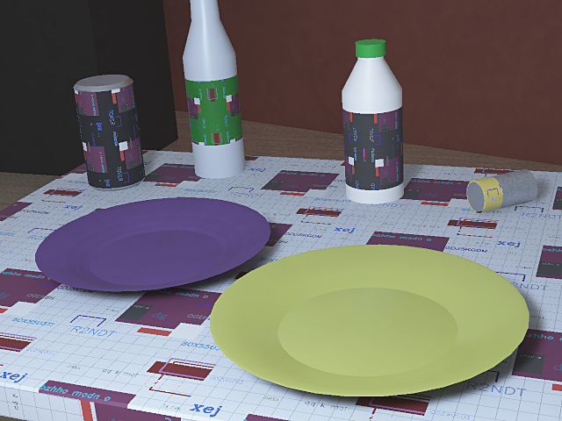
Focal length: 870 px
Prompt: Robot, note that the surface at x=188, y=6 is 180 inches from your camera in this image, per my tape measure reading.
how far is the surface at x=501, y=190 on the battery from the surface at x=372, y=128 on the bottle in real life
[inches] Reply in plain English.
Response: A straight line from the surface at x=372, y=128 on the bottle to the surface at x=501, y=190 on the battery would be 5.7 inches long.

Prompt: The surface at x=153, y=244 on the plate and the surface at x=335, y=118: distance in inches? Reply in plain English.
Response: The distance from the surface at x=153, y=244 on the plate to the surface at x=335, y=118 is 135.3 inches.

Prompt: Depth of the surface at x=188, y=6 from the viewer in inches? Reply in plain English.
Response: The surface at x=188, y=6 has a depth from the camera of 180 inches.

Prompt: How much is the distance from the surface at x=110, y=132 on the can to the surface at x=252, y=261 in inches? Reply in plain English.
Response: The surface at x=110, y=132 on the can and the surface at x=252, y=261 are 11.1 inches apart.

